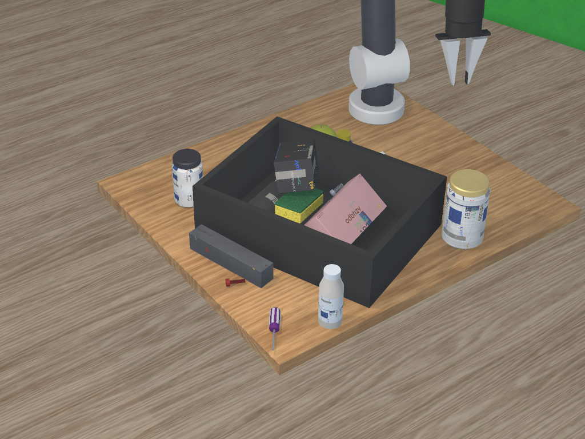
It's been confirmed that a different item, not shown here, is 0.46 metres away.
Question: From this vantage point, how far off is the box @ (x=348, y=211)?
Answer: 2.12 metres.

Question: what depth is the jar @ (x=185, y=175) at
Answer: 2.18 metres.

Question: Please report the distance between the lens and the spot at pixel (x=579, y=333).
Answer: 3.17 metres.

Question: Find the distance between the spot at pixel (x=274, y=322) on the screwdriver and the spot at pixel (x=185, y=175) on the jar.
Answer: 0.41 metres.

